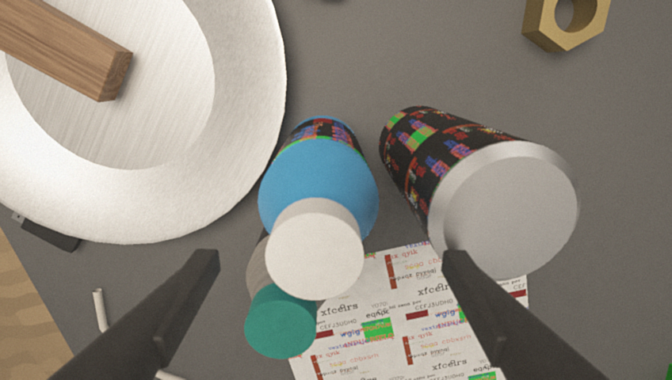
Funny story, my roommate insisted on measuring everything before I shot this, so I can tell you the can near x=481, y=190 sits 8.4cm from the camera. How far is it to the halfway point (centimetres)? 4.2 cm.
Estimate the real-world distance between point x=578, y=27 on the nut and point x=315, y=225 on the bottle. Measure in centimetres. 16.2 cm.
